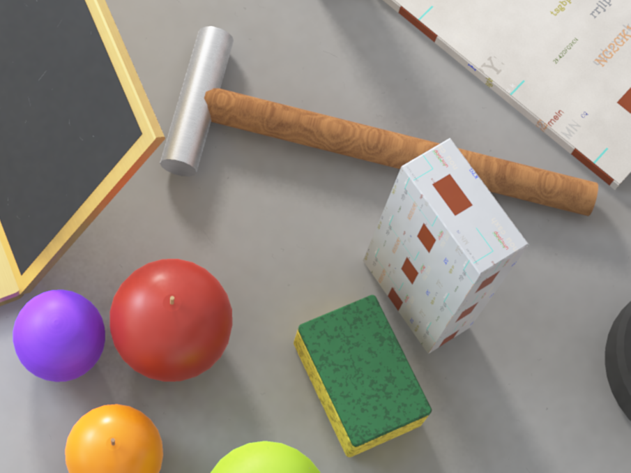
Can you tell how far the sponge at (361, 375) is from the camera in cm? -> 94
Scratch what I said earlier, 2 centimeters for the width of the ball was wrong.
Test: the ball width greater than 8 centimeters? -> no
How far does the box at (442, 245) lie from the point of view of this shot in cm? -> 87
